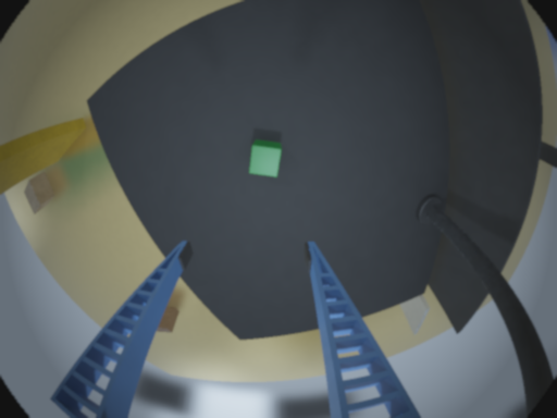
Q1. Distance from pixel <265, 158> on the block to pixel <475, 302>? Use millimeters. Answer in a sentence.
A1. The distance is about 749 mm.

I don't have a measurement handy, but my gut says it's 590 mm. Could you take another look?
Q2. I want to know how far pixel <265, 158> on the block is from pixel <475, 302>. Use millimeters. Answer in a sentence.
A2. I get 749 mm.

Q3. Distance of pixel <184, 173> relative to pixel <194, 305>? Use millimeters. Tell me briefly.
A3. Straight line: 1797 mm.

